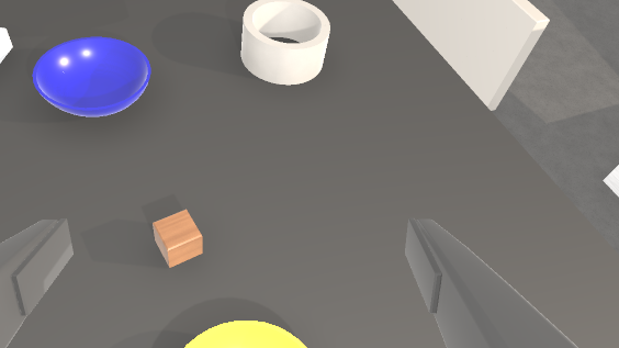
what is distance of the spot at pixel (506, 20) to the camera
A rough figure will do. 180cm.
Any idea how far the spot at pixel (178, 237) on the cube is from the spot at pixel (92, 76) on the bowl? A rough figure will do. 23cm.
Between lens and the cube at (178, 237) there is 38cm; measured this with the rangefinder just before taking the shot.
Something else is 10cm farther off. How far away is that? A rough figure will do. 48cm.
